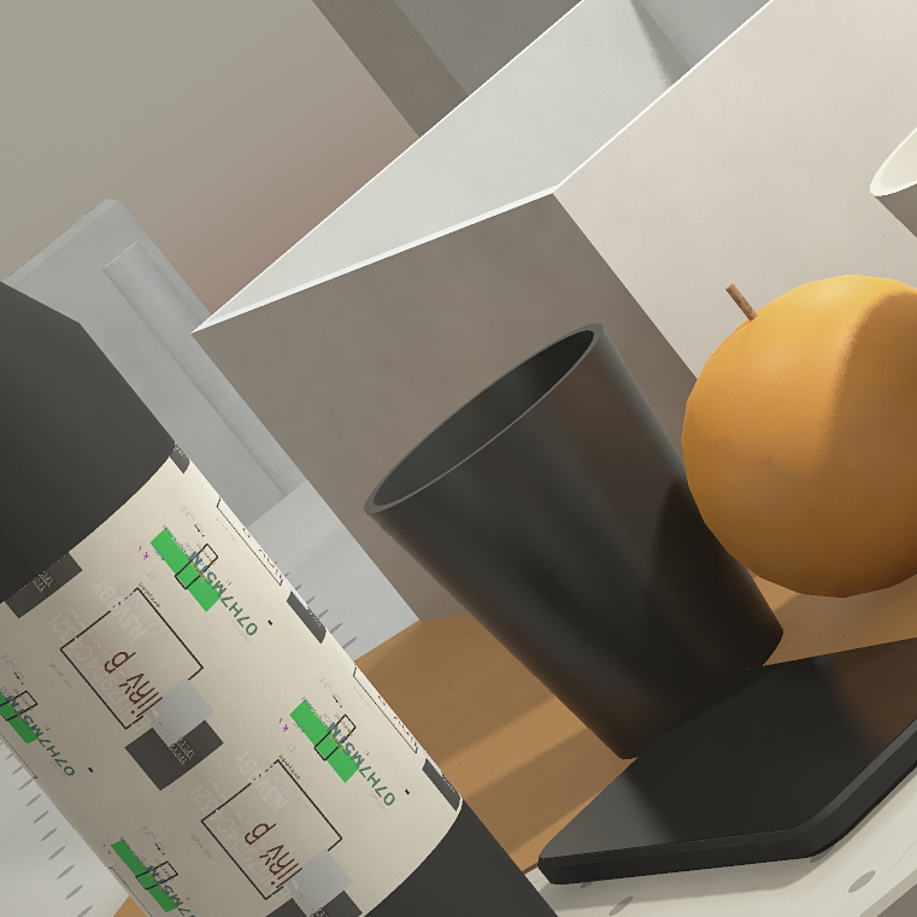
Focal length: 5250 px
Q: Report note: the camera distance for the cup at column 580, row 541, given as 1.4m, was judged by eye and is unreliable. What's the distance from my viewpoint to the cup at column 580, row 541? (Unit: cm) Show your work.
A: Real size ≈ 6.4 cm
Edges: (485, 627), (686, 480)
Apparent size = √((686 - 485)² + (627 - 480)²) = 249 px
Distance = focal length × real size / apparent size = 5250 × 6.4 / 249 = 134.9 cm
